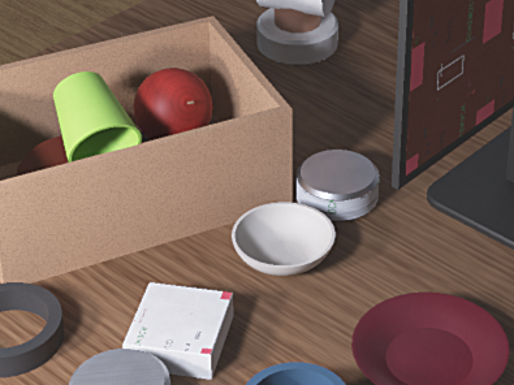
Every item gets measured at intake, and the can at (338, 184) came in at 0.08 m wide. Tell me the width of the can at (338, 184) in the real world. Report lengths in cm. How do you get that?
Physical span = 8.0 cm (from the question)
So the width is 8.0 cm.
